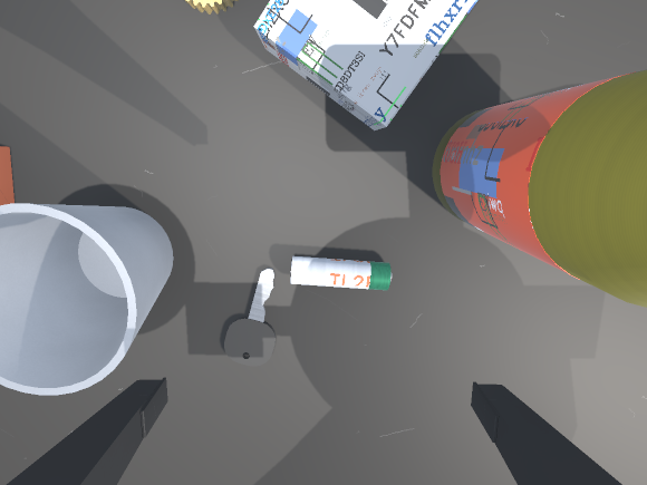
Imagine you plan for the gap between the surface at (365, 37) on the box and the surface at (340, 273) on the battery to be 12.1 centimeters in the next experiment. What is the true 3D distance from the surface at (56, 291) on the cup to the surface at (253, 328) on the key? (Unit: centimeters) 9.7 centimeters.
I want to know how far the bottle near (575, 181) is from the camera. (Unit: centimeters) 10.2 centimeters.
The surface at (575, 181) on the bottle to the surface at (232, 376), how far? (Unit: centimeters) 20 centimeters.
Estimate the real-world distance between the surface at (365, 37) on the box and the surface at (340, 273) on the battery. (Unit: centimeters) 10.6 centimeters.
